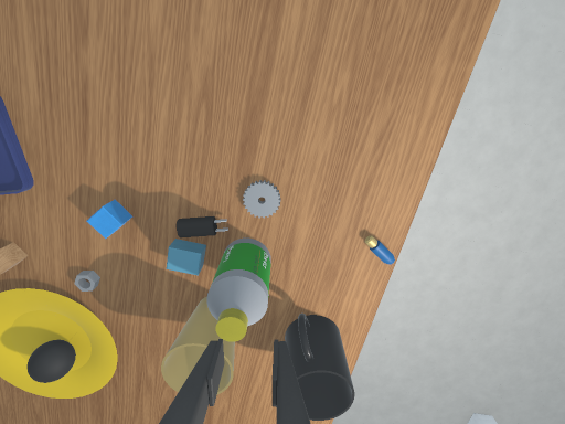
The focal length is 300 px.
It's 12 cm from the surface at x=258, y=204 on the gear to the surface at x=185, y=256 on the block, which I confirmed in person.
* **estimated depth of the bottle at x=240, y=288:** 32 cm
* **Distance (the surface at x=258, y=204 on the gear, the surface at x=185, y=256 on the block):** 12 cm
